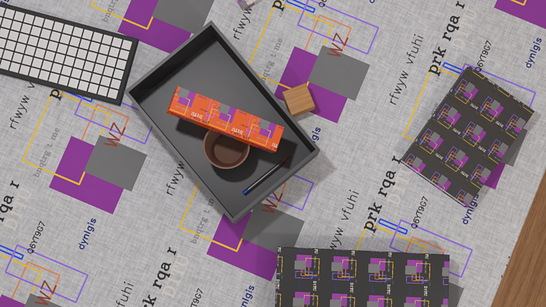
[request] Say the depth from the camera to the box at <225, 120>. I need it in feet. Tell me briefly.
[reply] Approximately 6ft.
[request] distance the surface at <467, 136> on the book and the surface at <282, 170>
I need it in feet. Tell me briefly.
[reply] Looks like 1ft.
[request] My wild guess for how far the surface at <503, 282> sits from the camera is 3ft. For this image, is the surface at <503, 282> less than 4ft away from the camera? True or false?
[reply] false
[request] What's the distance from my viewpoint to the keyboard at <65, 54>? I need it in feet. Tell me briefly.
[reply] Maybe 6ft.
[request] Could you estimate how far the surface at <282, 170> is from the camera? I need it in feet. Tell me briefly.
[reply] Estimated at 6ft.
